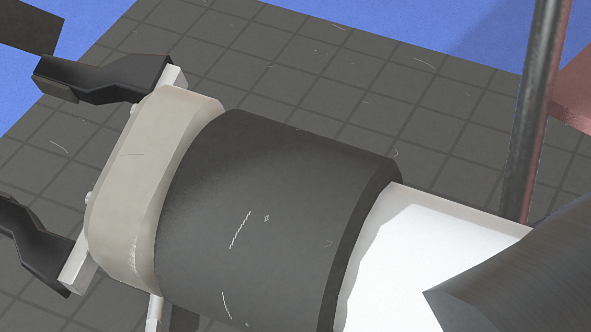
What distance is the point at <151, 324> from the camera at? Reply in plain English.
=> The depth of the point at <151, 324> is 64.5 centimeters.
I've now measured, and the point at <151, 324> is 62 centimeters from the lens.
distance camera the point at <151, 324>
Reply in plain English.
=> The range from the camera to the point at <151, 324> is 62 centimeters.
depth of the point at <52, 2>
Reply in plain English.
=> Along the camera's viewing axis, the point at <52, 2> is 231.3 centimeters out.
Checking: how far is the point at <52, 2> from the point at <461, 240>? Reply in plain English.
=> A straight line from the point at <52, 2> to the point at <461, 240> would be 209.7 centimeters long.
